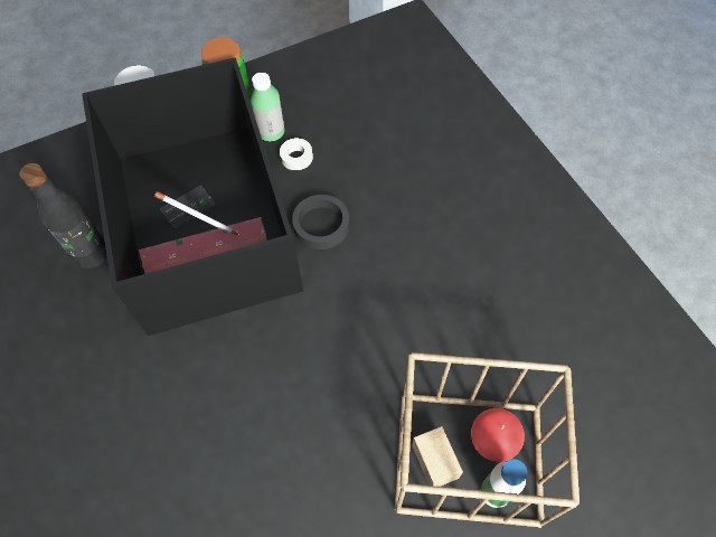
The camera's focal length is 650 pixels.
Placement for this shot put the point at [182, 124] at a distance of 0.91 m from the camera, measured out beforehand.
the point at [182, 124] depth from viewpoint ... 0.91 m
